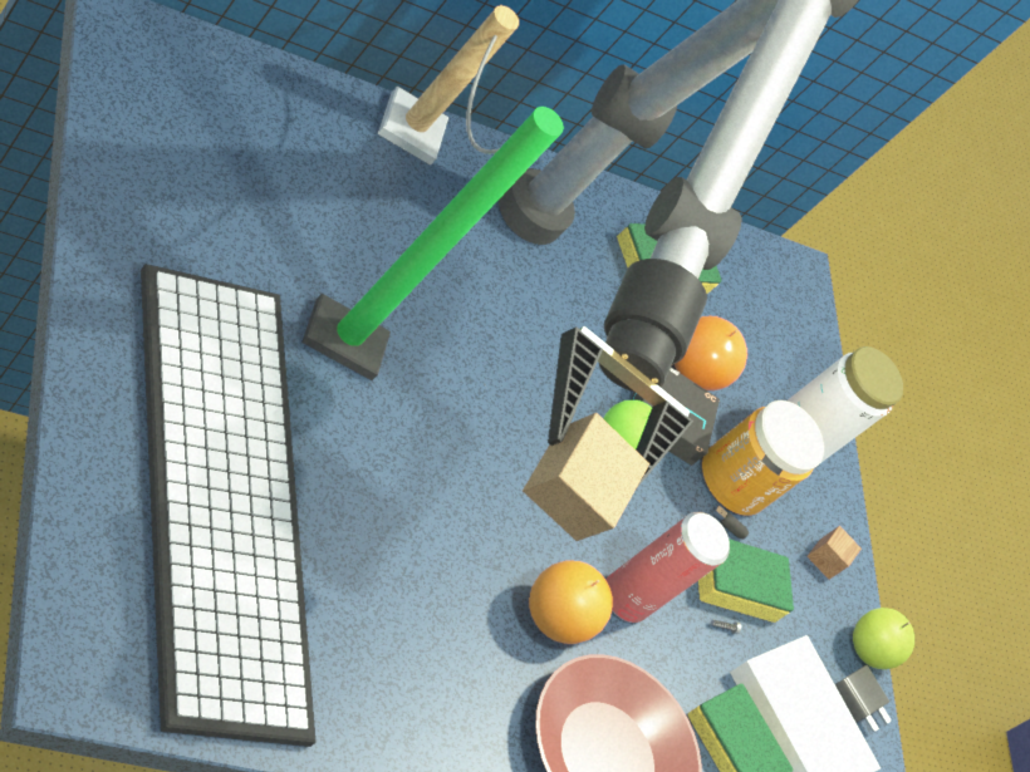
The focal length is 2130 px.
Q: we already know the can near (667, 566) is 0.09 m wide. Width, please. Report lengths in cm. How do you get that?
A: Physical span = 9.0 cm (your figure)
No estimate is needed, so the answer is 9.0 cm.
